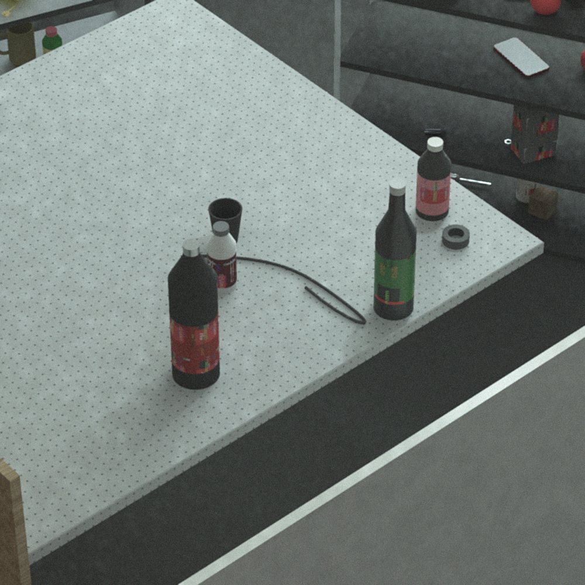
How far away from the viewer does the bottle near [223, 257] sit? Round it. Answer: 4.6 m
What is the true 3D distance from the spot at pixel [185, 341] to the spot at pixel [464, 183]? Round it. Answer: 1.8 m
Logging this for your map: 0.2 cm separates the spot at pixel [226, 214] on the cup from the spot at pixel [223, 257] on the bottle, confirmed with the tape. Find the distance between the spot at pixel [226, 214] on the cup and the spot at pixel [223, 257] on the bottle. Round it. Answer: 0.2 cm can't be right. It looks like about 0.2 m.
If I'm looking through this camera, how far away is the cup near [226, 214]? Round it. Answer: 4.8 m
